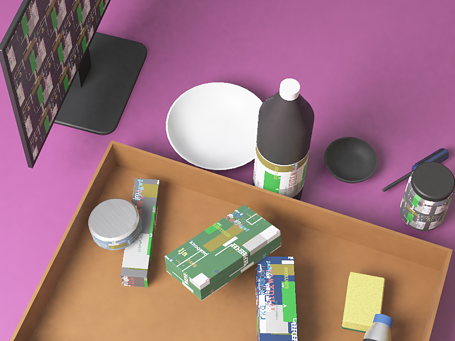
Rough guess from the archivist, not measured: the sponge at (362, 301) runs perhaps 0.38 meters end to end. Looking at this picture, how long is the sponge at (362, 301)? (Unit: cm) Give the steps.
Distance from the camera ≈ 164.8 cm
Edges: (359, 332), (367, 274)
Span in the image = √((367 − 359)² + (332 − 274)²) = 59 px
Focal length ≈ 1020 px
Actual span = distance from the camera × span in the image / focal length = 164.8 × 59 / 1020 = 9.5 cm
